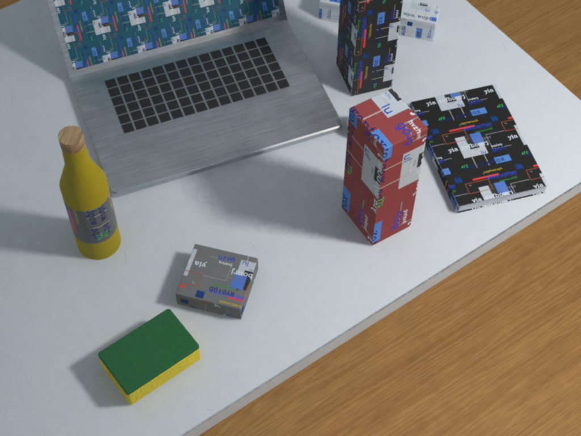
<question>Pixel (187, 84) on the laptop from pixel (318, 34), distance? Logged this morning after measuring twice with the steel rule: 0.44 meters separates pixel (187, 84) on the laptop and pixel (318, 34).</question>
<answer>0.44 meters</answer>
